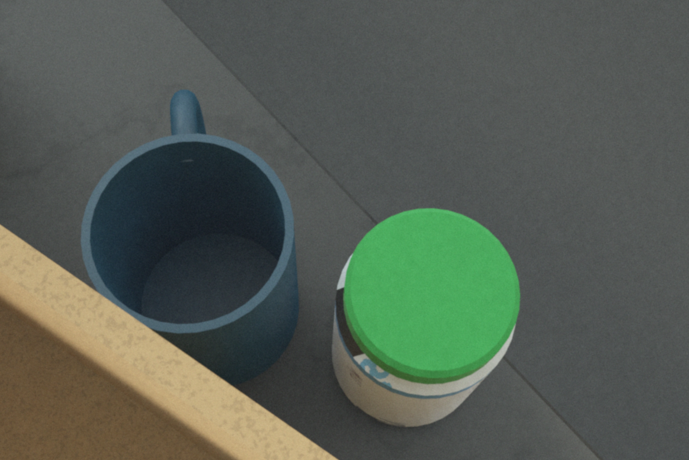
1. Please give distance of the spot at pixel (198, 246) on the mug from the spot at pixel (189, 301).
It's about 1 inch.
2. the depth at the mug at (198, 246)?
16 inches from the camera.
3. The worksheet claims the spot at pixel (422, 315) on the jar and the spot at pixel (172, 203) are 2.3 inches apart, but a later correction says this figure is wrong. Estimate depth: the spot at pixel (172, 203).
14.4 inches or so.
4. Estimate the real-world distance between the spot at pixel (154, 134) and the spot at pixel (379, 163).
I get 36.5 inches.
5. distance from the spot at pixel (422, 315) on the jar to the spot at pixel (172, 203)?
Around 4.8 inches, point to point.
